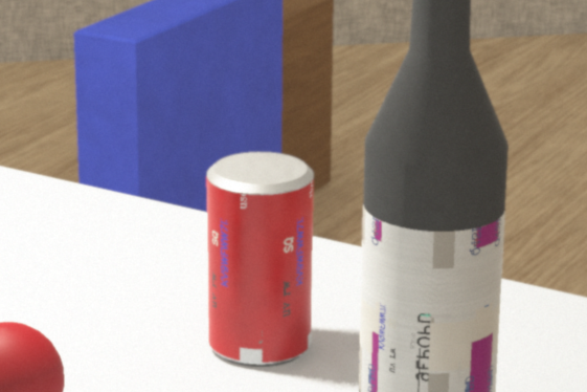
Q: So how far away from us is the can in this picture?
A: The depth is 108.8 cm.
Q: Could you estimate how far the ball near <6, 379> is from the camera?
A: The ball near <6, 379> sits about 100 cm away.
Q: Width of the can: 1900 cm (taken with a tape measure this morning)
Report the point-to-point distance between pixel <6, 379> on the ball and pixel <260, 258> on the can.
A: Just about 18.2 cm.
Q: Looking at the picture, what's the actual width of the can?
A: That 1900 cm doesn't fit this picture. I'd estimate 6.5 cm.
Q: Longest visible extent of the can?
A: It's 13.3 cm long.
